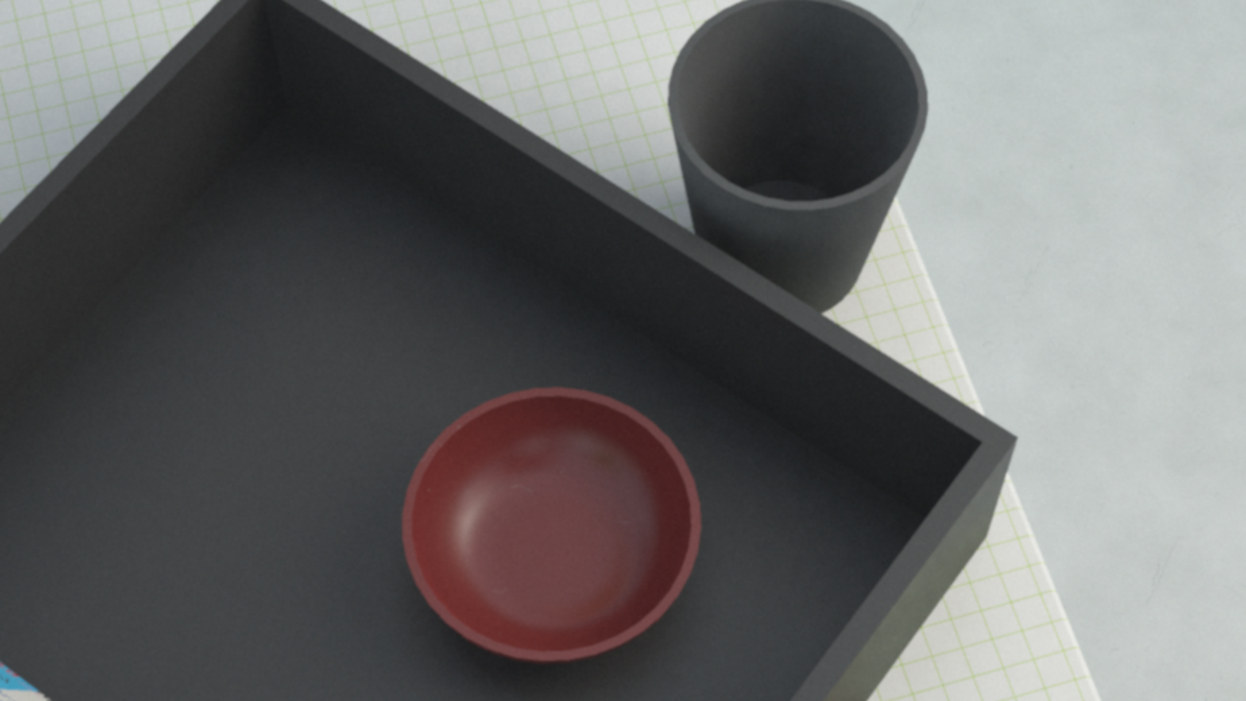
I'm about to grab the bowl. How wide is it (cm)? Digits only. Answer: 9.4
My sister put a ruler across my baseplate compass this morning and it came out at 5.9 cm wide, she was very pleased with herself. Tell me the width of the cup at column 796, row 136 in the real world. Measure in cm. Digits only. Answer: 8.1
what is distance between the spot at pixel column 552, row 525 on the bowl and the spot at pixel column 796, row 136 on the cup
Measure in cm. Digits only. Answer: 16.2
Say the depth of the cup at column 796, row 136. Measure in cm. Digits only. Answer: 87.7
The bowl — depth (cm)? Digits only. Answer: 83.1
